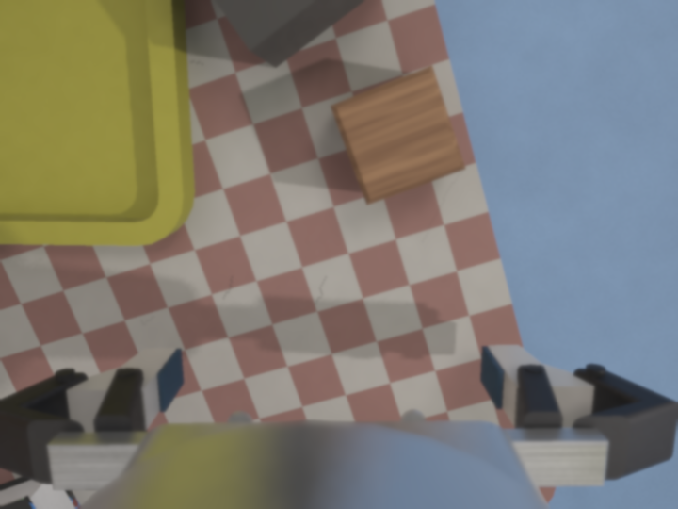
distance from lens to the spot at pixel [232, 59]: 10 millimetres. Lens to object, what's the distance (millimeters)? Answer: Roughly 155 millimetres. The 10 millimetres figure must have the wrong number or unit.
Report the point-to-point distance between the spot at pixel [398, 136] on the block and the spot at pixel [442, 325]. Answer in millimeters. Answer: roughly 67 millimetres
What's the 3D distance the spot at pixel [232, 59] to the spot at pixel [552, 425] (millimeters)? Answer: roughly 125 millimetres
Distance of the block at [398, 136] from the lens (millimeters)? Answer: roughly 132 millimetres
